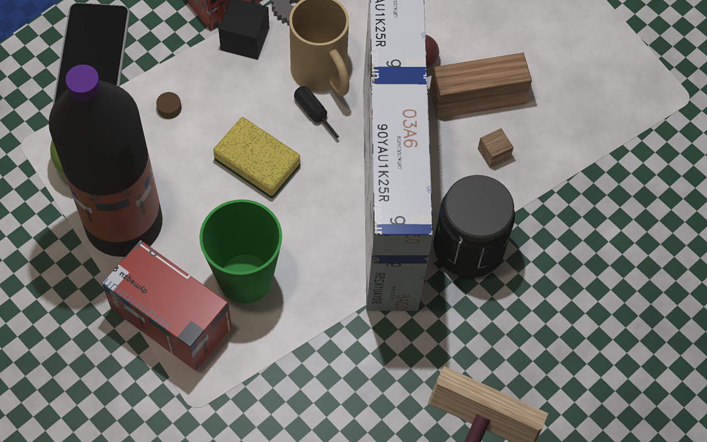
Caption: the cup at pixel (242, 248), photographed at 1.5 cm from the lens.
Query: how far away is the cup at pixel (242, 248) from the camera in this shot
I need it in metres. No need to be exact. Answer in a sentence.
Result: I think there's been a mix-up: it looks like 1.5 meters, not 1.5 cm.
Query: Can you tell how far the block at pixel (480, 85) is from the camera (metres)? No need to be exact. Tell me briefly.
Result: Roughly 1.6 meters from the viewpoint.
